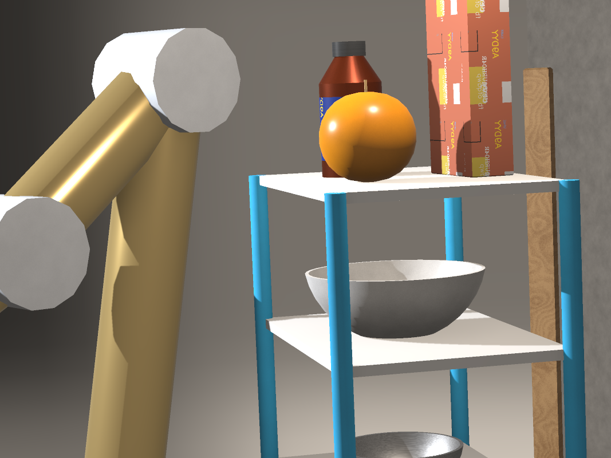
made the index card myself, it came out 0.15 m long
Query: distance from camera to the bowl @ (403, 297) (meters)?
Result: Approximately 1.38 m
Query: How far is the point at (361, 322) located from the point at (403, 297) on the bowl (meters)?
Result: Approximately 0.05 m
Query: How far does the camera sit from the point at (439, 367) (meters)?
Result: Approximately 1.31 m
